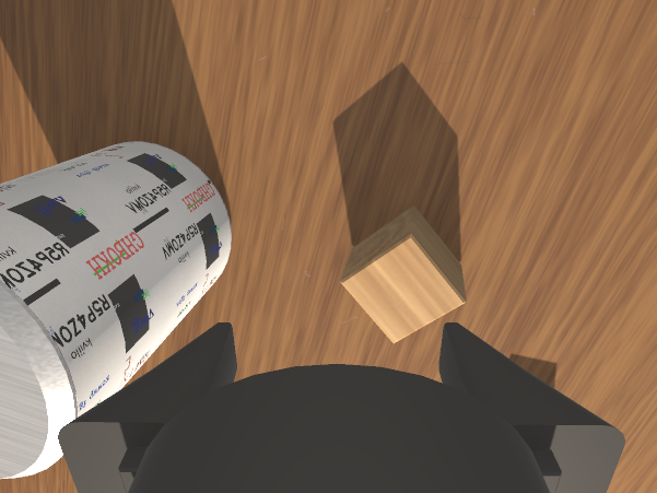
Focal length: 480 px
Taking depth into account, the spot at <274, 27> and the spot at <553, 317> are 15.7 centimetres apart.
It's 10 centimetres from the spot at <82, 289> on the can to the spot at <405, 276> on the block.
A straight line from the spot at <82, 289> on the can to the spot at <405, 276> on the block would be 10 centimetres long.
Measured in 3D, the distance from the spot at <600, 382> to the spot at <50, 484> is 32.7 centimetres.
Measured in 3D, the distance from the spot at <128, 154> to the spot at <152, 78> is 3.5 centimetres.
